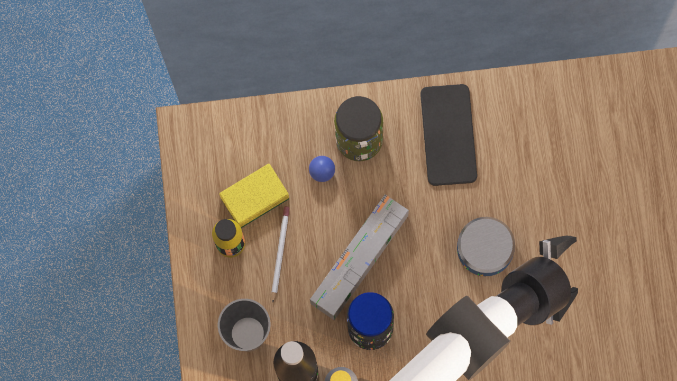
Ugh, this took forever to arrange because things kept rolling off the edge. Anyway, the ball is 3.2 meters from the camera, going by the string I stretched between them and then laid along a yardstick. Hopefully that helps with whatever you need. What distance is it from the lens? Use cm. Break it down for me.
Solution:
Distance from the camera = 320.0 cm (as stated)
No estimate is needed, so the answer is 320.0 cm.
